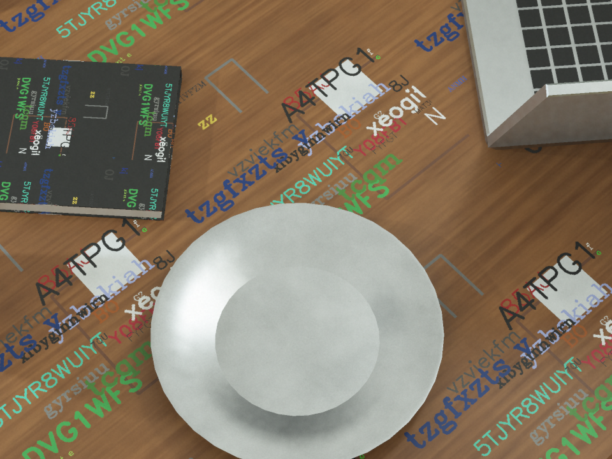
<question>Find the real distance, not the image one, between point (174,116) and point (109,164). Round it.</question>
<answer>~6 centimeters</answer>
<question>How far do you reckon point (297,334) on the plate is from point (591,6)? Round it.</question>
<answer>~36 centimeters</answer>
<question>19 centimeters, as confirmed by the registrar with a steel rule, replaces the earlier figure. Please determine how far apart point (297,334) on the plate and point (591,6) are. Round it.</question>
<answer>19 centimeters</answer>
